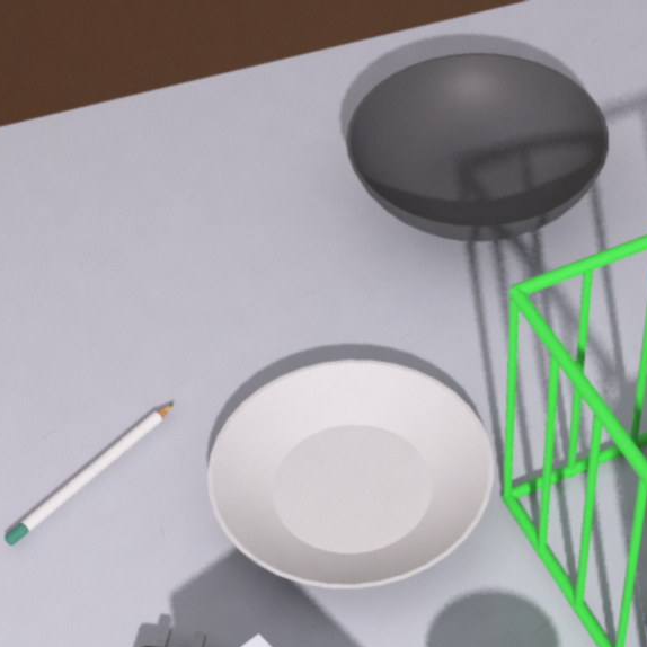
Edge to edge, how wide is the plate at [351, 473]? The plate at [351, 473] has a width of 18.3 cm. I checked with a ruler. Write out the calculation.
True size = 18.3 cm, as given
So the width is 18.3 cm.
